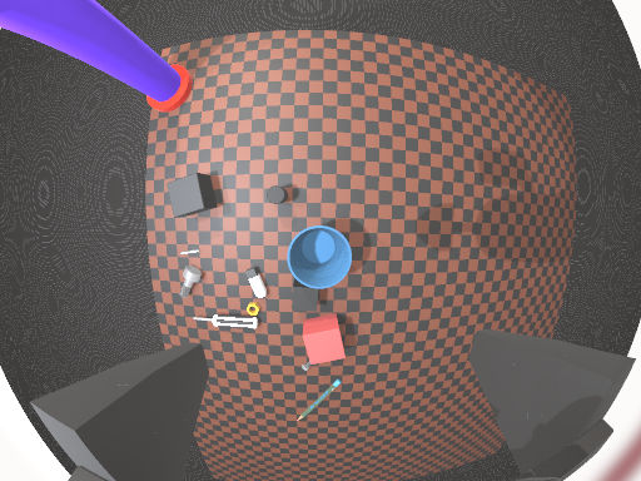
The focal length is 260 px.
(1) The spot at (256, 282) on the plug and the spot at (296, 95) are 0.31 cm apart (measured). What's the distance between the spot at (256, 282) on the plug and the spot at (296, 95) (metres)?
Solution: That 0.31 cm doesn't fit this picture. I'd estimate 0.306 m.
